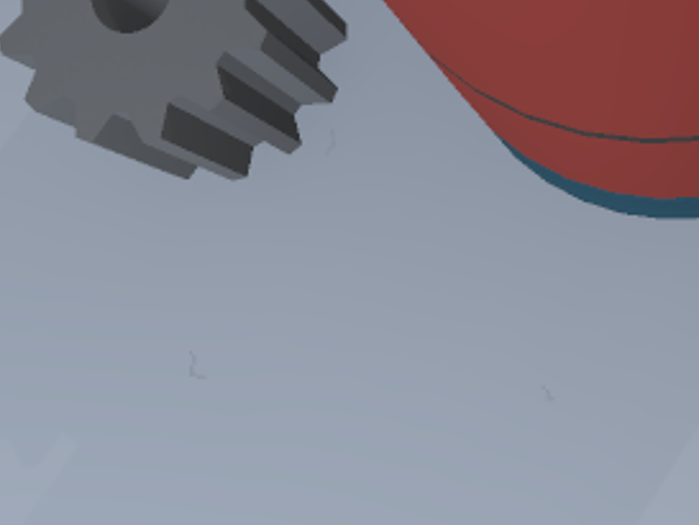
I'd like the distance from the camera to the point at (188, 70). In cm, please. 11.5 centimeters
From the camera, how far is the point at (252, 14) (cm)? 11.6 centimeters
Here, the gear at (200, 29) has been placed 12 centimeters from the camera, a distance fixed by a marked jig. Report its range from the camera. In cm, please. 12 centimeters
